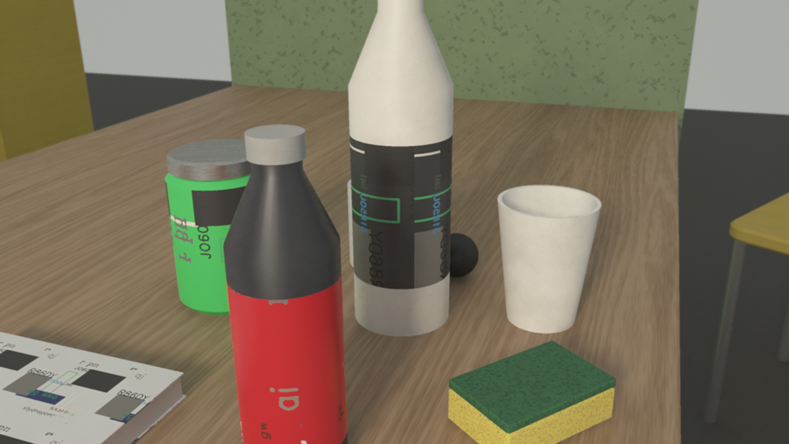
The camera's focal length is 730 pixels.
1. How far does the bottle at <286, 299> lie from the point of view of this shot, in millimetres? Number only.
365
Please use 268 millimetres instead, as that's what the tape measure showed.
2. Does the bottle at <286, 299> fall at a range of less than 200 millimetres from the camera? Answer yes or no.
No
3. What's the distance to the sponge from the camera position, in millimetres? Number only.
318
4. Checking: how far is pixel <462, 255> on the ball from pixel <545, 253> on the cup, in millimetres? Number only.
85
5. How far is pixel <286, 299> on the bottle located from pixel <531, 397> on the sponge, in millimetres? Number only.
121
